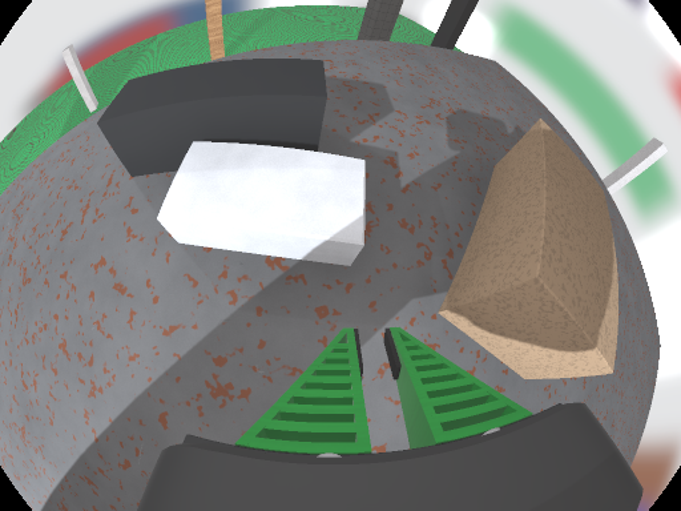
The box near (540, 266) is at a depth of 8 centimeters.
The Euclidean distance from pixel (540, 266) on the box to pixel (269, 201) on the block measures 13 centimeters.
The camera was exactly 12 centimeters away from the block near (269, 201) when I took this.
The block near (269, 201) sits 12 centimeters from the camera.
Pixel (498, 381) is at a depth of 14 centimeters.
